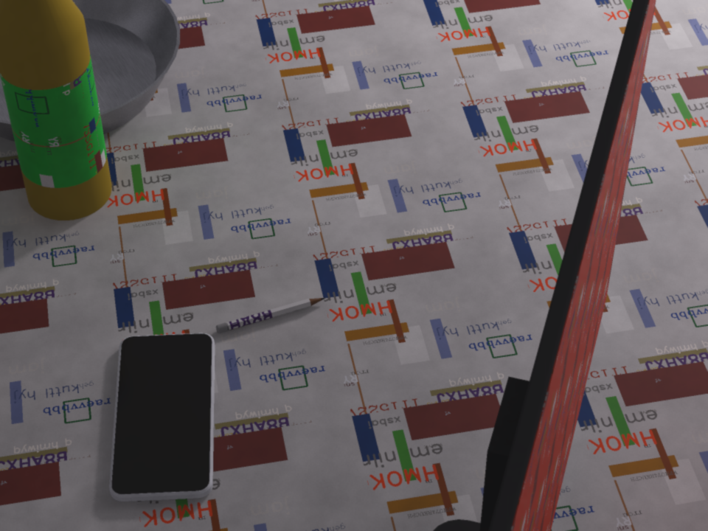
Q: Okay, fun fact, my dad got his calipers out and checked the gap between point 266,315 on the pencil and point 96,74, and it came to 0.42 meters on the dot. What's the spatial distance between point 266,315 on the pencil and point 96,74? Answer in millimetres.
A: It comes to 420 mm.
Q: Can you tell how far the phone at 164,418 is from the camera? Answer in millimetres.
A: The depth is 1384 mm.
